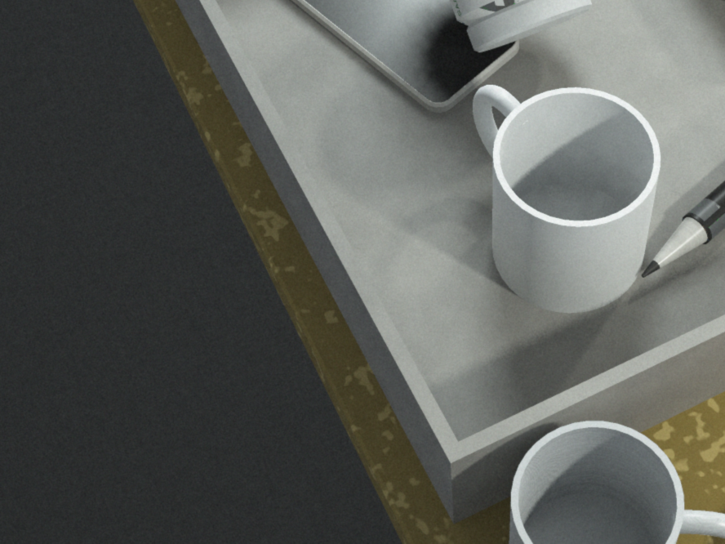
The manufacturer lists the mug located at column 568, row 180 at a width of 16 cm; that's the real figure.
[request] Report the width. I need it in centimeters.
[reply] 16
